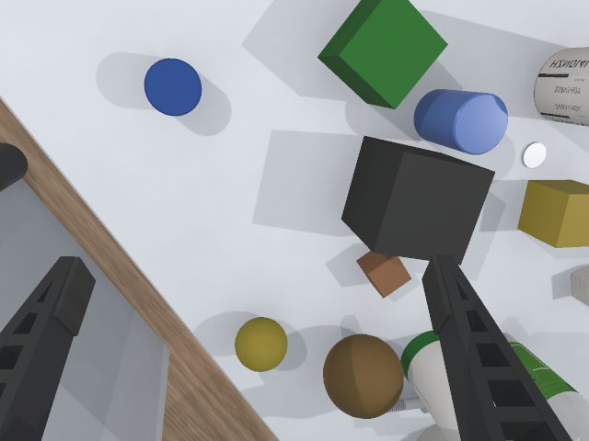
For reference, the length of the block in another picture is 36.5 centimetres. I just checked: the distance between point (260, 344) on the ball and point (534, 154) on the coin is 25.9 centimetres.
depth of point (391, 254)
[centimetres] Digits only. 26.9
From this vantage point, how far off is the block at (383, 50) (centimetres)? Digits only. 24.3
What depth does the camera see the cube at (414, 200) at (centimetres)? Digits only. 26
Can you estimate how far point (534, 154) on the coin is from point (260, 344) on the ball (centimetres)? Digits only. 25.9
